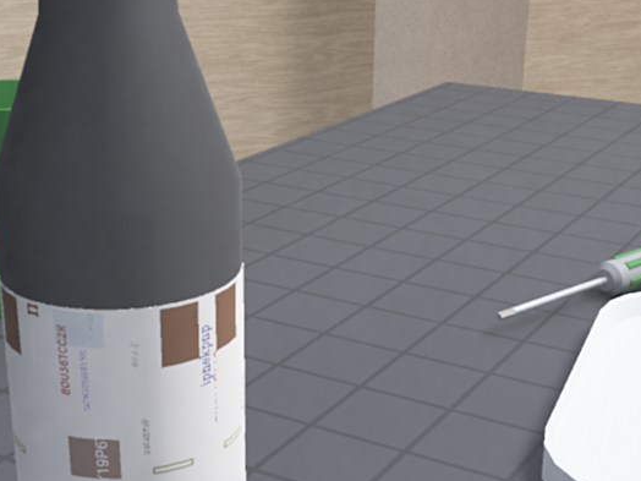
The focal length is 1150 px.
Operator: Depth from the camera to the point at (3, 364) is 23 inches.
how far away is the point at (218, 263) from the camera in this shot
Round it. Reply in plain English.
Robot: The camera is 12 inches from the point at (218, 263).
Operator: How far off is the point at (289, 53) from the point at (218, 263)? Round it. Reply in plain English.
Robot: I get 127 inches.
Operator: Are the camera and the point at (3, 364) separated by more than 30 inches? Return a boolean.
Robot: false
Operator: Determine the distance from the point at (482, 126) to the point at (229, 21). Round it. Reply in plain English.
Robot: It comes to 93 inches.
